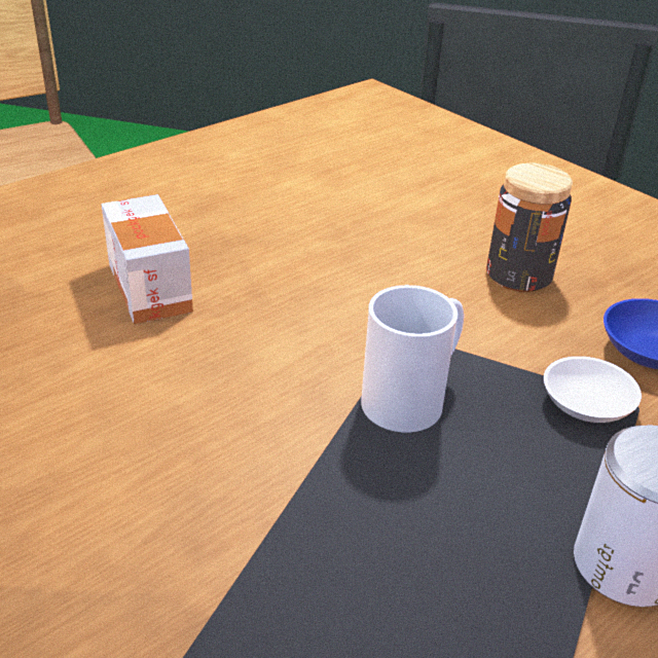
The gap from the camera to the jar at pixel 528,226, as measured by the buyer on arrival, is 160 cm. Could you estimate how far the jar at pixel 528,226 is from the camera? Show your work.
Depth ≈ 160.0 cm (from the question)
There's nothing to calculate: the depth is 160.0 cm.
